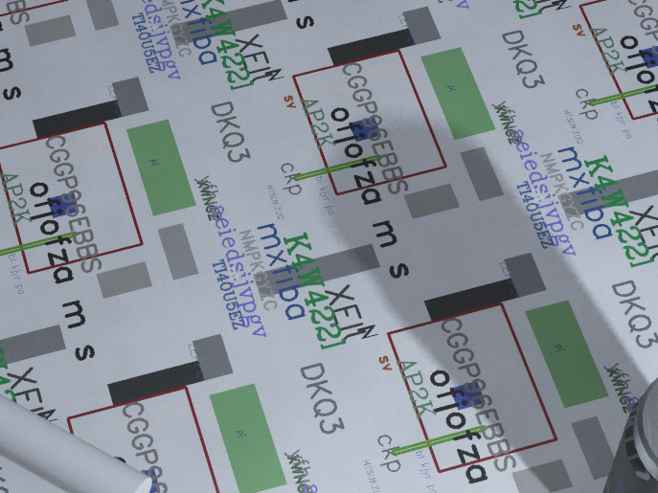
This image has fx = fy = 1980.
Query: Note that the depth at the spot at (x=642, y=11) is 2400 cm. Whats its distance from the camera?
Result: It looks closer to 114 cm, so I'd double-check that 2400 cm.
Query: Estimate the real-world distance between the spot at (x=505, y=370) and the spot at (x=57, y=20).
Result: Approximately 33.1 cm
